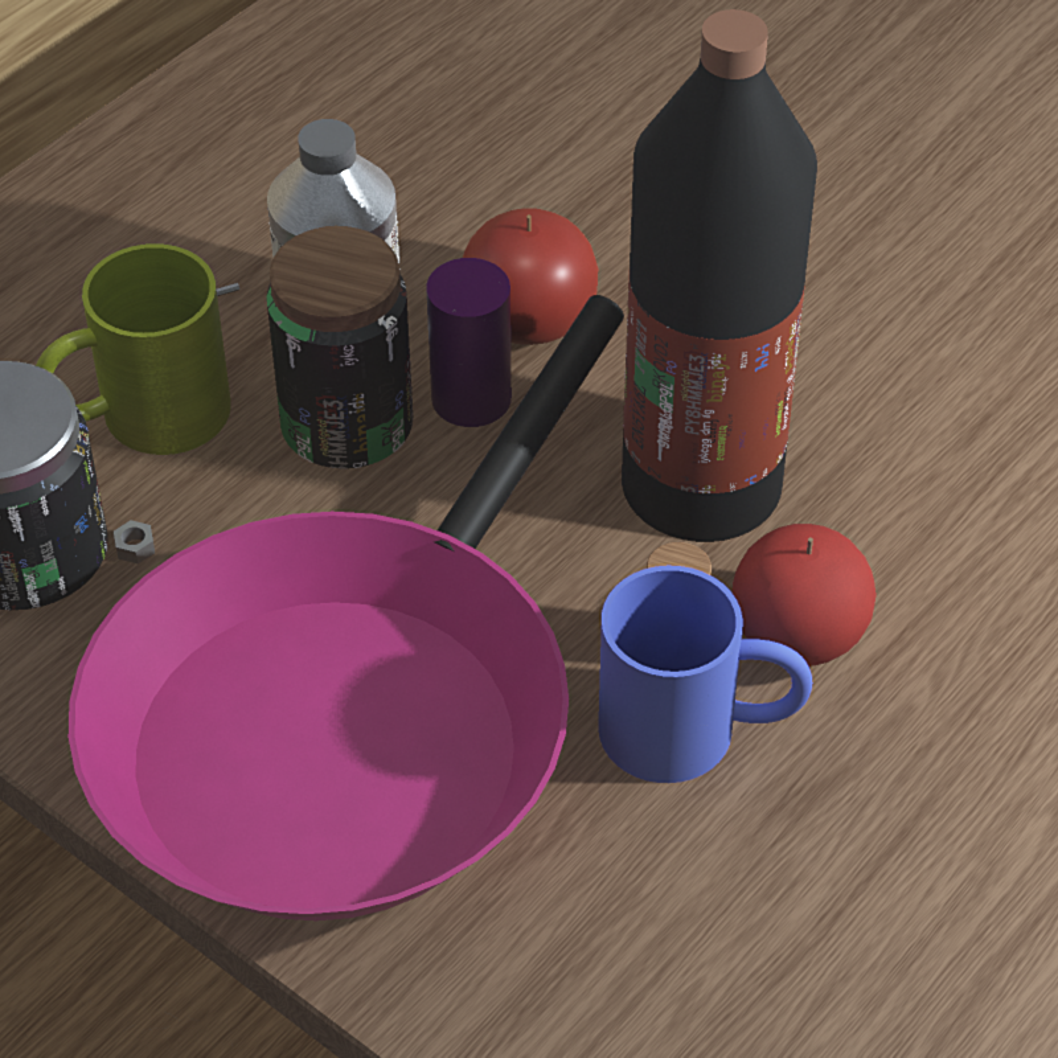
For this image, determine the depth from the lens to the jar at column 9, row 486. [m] 1.29 m
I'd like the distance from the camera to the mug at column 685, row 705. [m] 1.26 m
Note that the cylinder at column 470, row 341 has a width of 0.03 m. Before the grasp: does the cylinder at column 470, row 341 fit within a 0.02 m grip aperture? no
